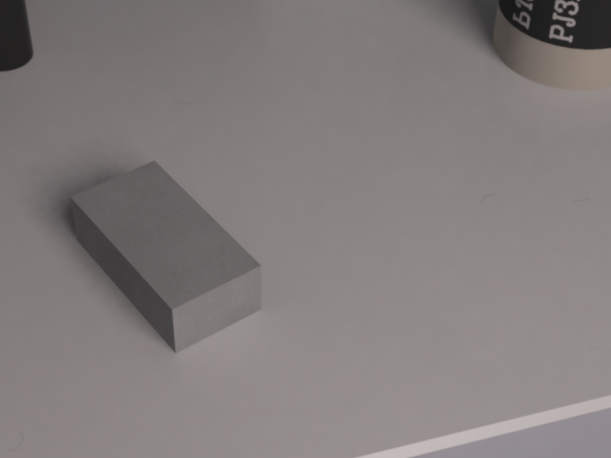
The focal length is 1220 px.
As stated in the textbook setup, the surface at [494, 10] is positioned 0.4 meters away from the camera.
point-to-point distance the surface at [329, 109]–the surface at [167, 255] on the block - 0.09 meters
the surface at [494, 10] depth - 0.4 meters
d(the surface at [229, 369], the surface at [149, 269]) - 0.03 meters
